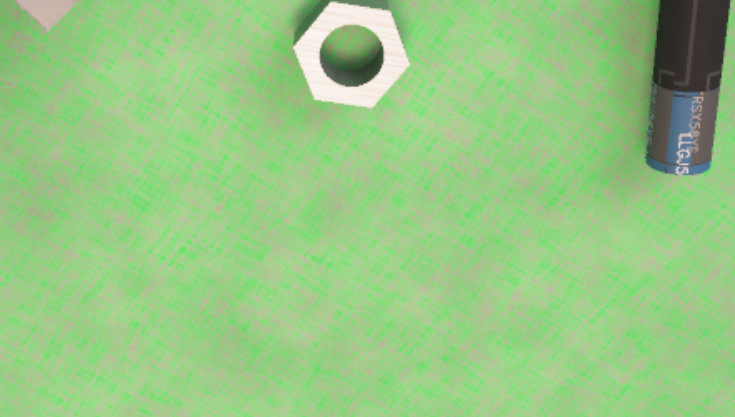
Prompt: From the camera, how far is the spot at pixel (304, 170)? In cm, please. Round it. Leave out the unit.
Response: 36

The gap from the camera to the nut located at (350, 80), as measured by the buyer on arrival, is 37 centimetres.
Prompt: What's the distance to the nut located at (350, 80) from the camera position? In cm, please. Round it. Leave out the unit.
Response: 37

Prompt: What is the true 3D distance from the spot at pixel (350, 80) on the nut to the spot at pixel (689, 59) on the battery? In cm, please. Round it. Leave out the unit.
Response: 12

